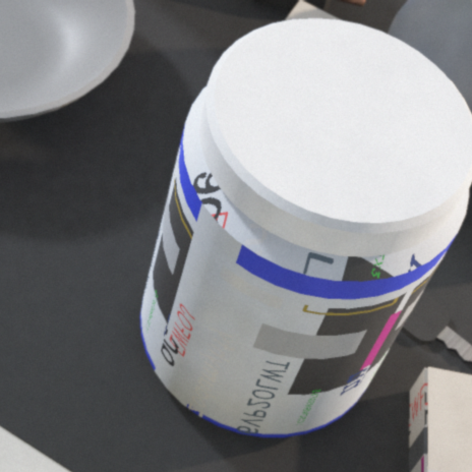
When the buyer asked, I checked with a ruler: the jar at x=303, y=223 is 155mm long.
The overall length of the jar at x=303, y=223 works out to 155mm.
